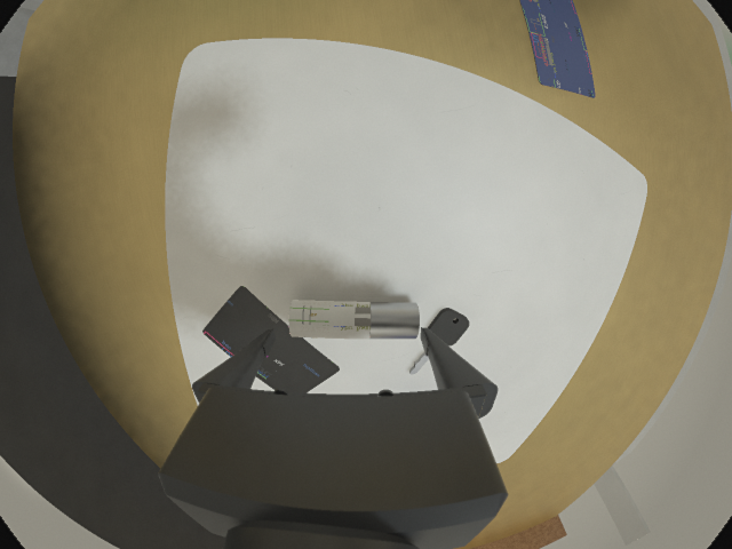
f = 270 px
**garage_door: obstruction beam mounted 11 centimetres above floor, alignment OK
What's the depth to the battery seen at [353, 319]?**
14 centimetres

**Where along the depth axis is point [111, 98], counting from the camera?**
9.7 centimetres

